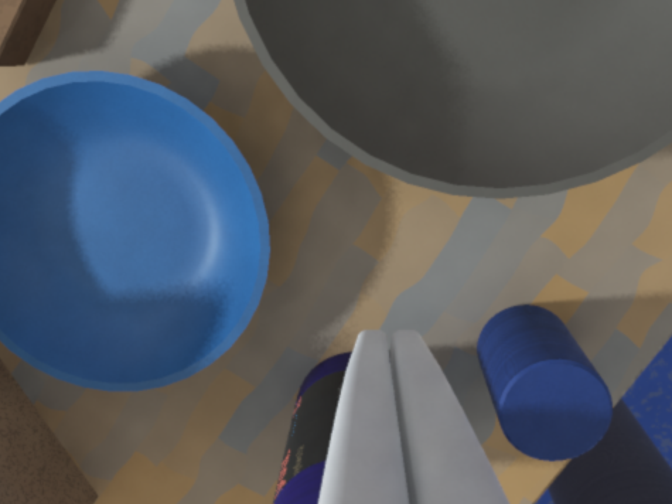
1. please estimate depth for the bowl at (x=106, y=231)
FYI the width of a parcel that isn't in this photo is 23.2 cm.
24.4 cm
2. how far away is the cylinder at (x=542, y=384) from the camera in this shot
20.4 cm
